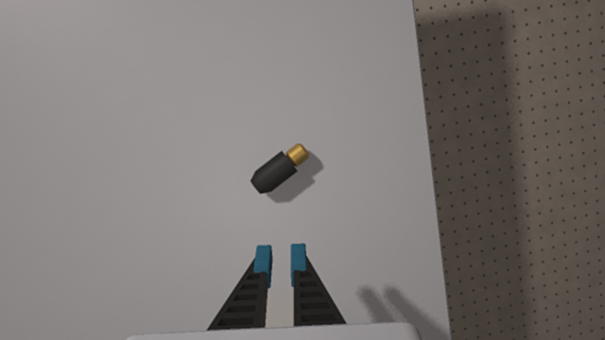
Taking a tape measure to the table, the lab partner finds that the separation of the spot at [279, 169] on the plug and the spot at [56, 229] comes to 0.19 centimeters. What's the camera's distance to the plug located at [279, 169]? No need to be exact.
Roughly 23 centimeters.

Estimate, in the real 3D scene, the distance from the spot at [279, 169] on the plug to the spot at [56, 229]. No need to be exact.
That 0.19 centimeters doesn't fit this picture. I'd estimate 16 centimeters.

